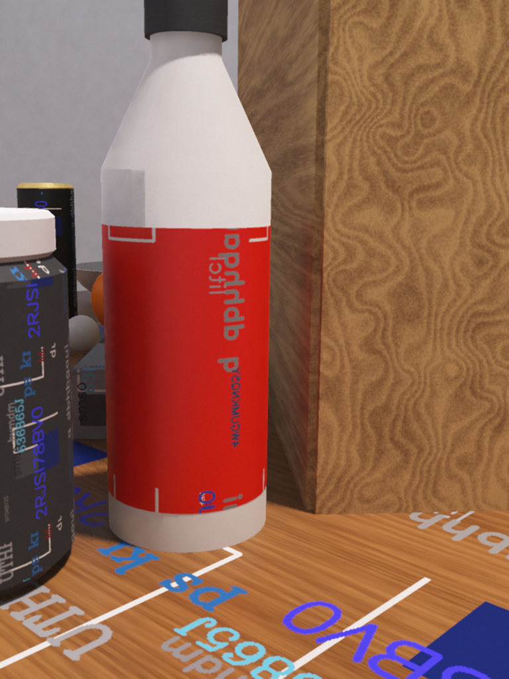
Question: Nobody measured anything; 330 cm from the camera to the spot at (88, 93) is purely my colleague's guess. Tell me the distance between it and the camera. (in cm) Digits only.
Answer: 409.7

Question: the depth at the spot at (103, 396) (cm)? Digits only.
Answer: 40.8

